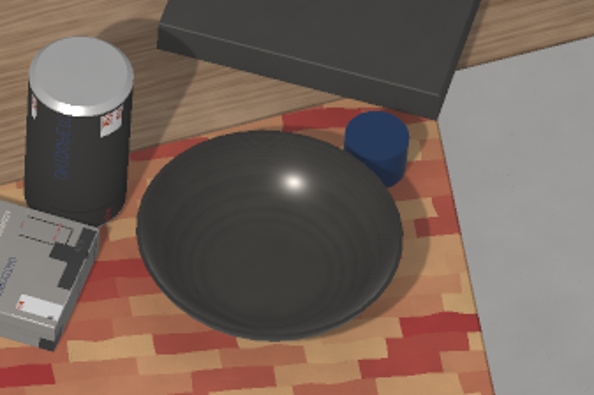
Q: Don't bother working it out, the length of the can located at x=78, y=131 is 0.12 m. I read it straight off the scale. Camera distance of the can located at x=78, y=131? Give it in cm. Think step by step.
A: Actual size ≈ 12.0 cm (as stated)
Edge pixels: (72, 219), (83, 38)
Size in the image = √((83 - 72)² + (219 - 38)²) = 181 px
Focal length ≈ 6500 px
Distance = focal length · actual size / size in the image = 6500 · 12.0 / 181 = 430.9 cm
